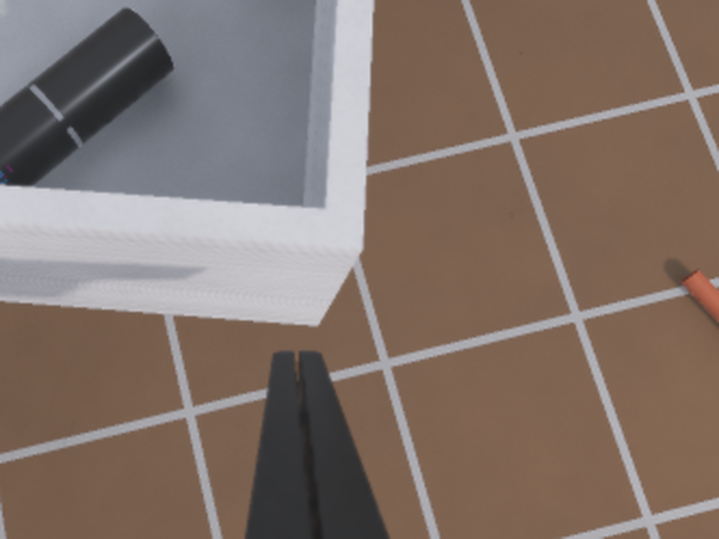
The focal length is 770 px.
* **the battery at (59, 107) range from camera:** 18.2 centimeters
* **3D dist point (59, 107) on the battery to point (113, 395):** 7.5 centimeters
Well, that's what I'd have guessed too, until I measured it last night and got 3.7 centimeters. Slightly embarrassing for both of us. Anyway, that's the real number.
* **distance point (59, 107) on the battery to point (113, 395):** 3.7 centimeters
